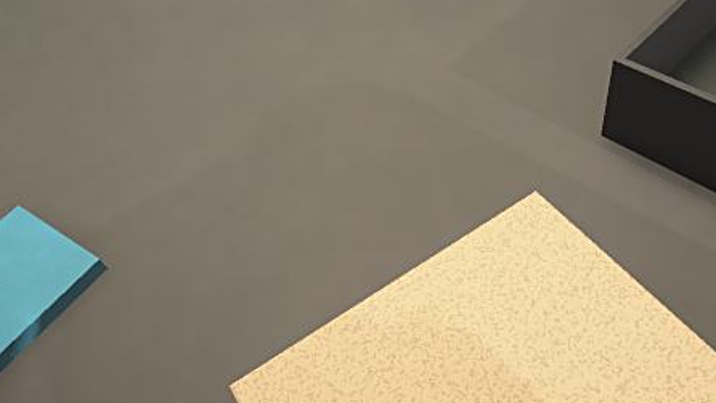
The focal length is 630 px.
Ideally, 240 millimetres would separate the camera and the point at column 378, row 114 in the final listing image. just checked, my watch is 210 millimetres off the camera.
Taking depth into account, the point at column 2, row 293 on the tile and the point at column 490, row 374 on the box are 208 millimetres apart.
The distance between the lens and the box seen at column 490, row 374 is 127 millimetres.
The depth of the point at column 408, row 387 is 129 millimetres.
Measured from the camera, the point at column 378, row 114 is 288 millimetres away.
